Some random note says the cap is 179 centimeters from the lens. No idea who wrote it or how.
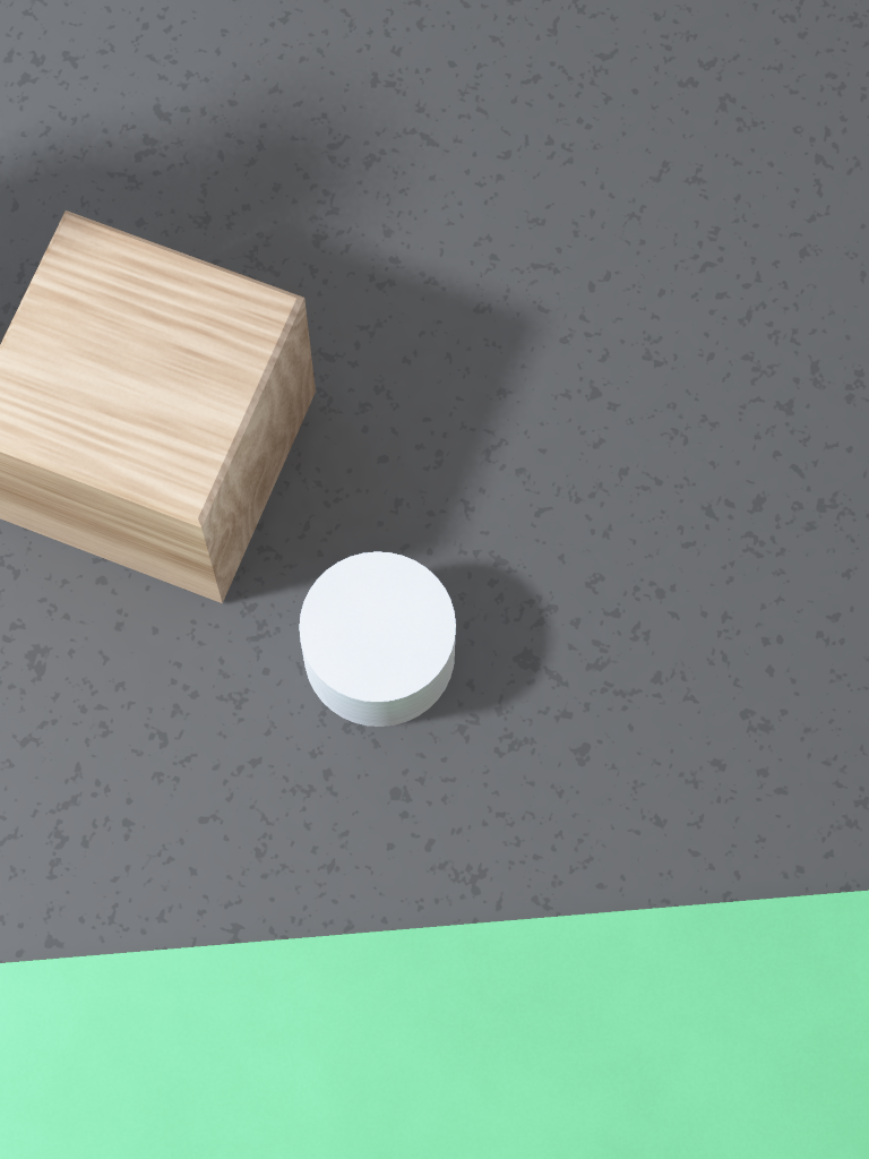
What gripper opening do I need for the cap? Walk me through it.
Depth ≈ 57.3 cm
Opposite edges: (302, 646), (455, 632)
Size in pixels = √((455 − 302)² + (646 − 632)²) = 154 px
Focal length ≈ 2440 px
Actual size = depth × size in pixels / focal length = 57.3 × 154 / 2440 = 3.6 cm
